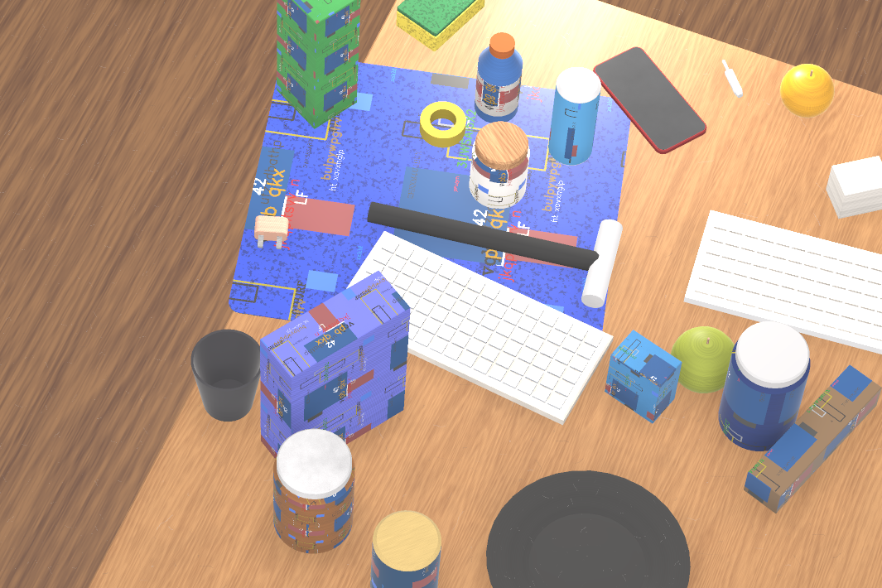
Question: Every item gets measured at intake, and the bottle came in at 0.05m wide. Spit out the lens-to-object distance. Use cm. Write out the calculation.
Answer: Actual size = 5.0 cm (given)
Endpoints: (477, 75), (520, 79)
Size in pixels = √((520 - 477)² + (79 - 75)²) = 43 px
Focal length ≈ 3100 px
Distance = focal length · actual size / size in pixels = 3100 · 5.0 / 43 = 360.5 cm
